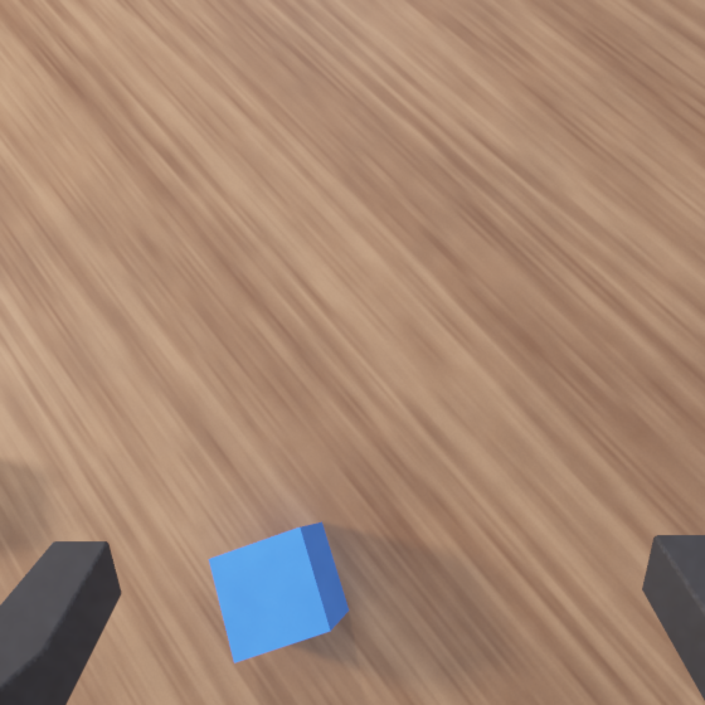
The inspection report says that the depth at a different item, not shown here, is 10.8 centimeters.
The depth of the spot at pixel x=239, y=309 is 25.3 centimeters.
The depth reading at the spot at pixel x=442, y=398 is 22.9 centimeters.
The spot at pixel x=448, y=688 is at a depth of 20.5 centimeters.
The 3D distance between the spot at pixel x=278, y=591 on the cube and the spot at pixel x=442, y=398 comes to 9.3 centimeters.
